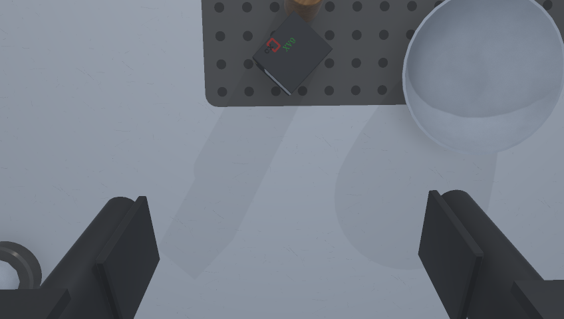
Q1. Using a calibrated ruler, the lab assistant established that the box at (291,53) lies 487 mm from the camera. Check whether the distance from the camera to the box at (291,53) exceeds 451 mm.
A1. Yes

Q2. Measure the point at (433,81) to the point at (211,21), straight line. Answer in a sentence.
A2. The 3D distance between the point at (433,81) and the point at (211,21) comes to 377 mm.

